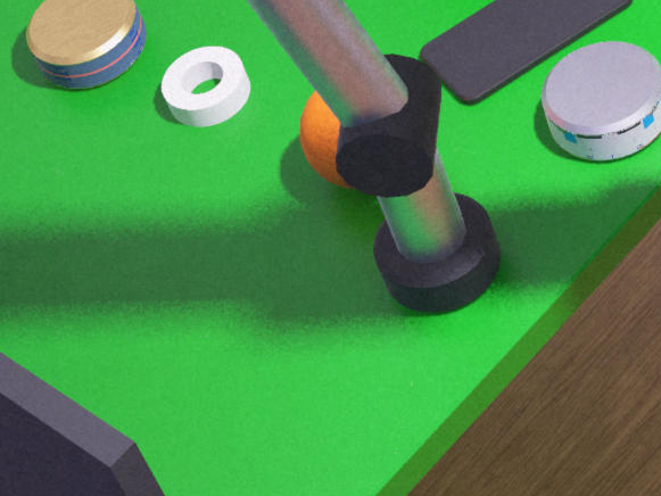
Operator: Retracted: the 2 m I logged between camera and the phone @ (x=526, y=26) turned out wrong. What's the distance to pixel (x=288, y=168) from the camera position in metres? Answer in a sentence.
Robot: It's roughly 1.9 m from the lens.
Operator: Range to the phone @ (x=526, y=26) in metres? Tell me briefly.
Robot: 1.9 m.
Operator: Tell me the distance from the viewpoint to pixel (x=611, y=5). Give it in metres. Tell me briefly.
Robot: Roughly 1.9 m from the viewpoint.
